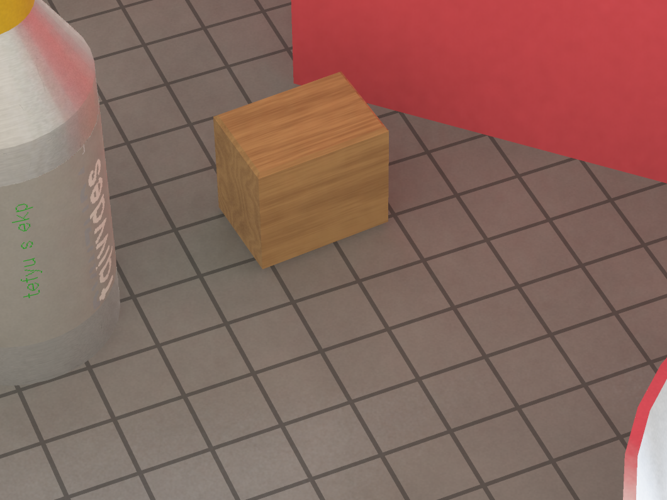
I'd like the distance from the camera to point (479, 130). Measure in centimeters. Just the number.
68.6
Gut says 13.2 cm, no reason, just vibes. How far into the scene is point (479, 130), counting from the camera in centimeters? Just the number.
68.6
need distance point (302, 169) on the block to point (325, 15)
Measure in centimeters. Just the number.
6.8
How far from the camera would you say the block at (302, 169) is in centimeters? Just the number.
62.9
